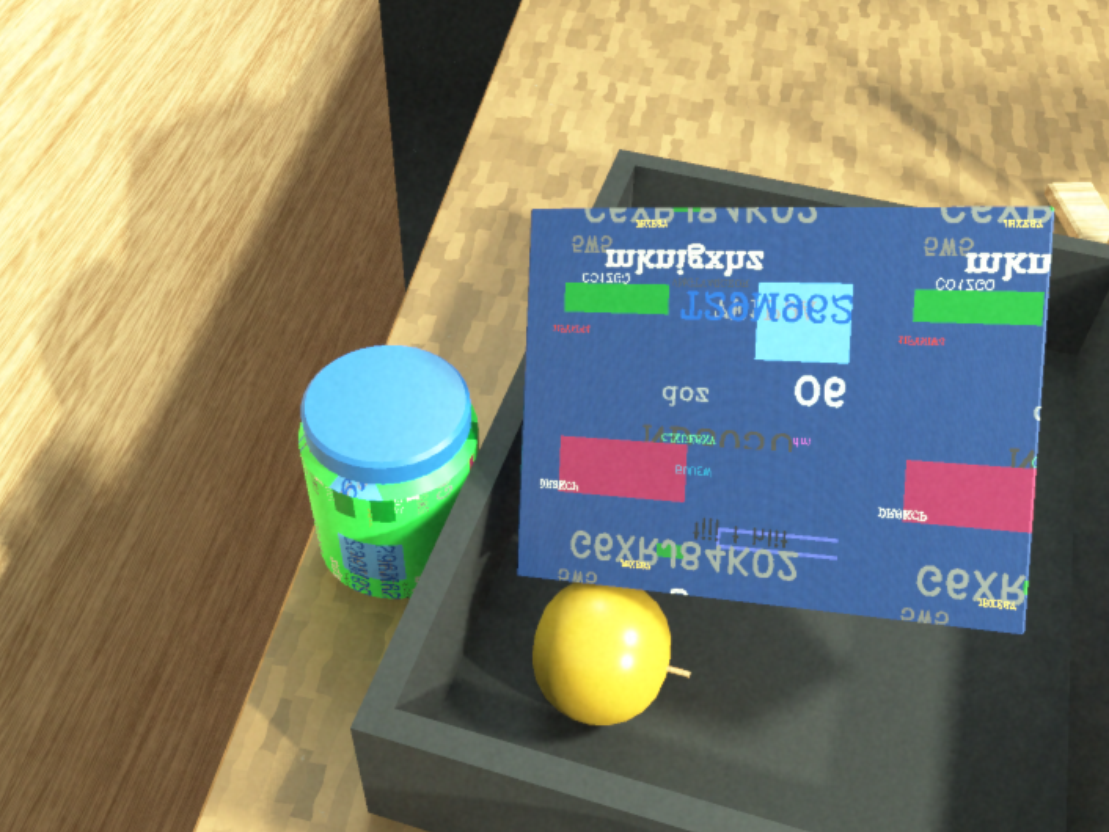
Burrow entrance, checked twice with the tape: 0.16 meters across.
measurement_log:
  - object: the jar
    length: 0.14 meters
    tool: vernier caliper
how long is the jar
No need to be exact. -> 0.14 meters
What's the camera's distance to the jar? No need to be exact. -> 0.63 meters
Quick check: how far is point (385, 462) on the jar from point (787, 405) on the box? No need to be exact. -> 0.21 meters
